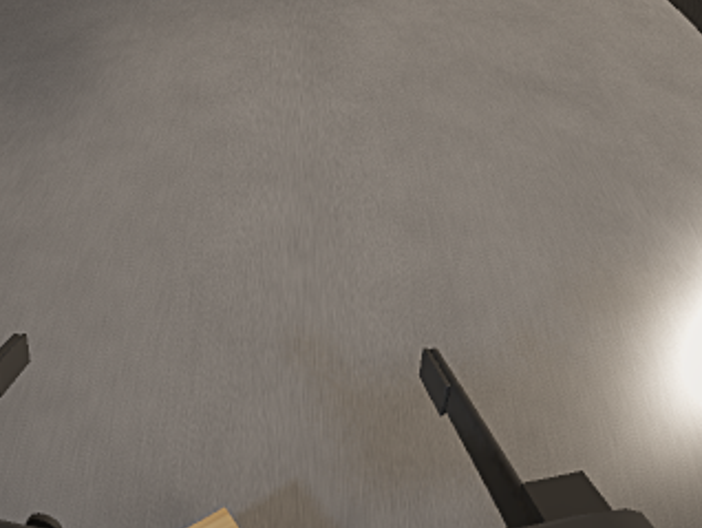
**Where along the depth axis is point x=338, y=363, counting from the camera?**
27.4 cm.

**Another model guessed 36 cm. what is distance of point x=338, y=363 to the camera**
27.4 cm.

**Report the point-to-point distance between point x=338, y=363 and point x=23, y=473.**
16.8 cm.

